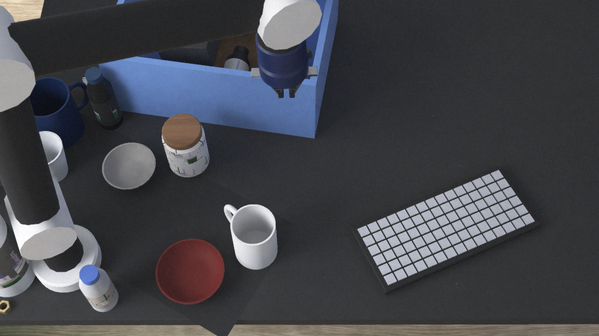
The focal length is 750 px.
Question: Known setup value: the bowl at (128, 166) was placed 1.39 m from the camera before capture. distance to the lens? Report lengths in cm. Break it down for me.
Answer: Depth ≈ 139.0 cm (given)
No estimate is needed, so the answer is 139.0 cm.
